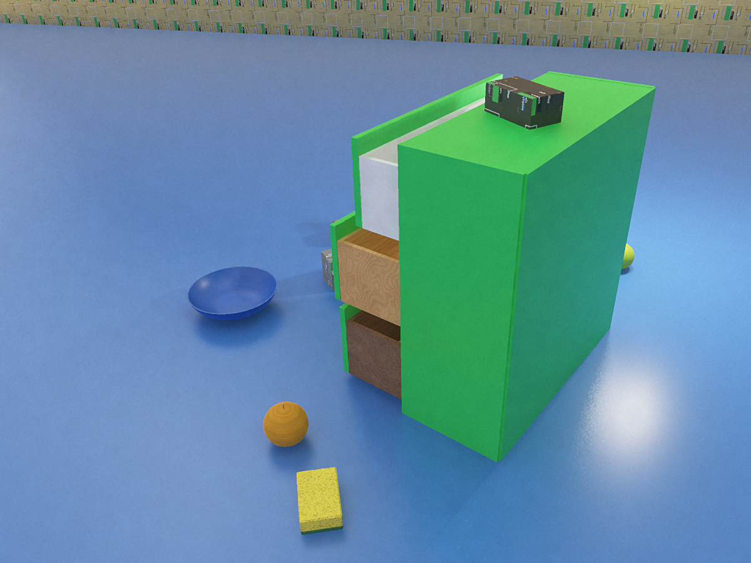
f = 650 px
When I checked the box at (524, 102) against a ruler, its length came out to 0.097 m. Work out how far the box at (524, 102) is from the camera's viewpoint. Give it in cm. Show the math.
Physical size = 9.7 cm, as given
Edges: (486, 90), (561, 115)
Size in pixels = sqrt((561 - 486)**2 + (115 - 90)**2) = 79 px
Distance = focal length * physical size / size in pixels = 650 * 9.7 / 79 = 79.8 cm
